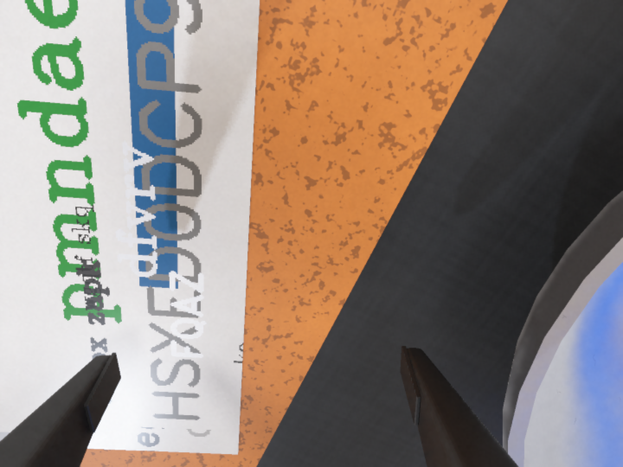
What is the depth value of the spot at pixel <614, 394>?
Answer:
I'd estimate 5.2in.
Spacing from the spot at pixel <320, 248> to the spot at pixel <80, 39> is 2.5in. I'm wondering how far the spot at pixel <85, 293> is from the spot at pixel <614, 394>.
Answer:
It comes to 5.3in.
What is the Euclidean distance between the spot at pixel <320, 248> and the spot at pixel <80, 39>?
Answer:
2.5in, as you mentioned.
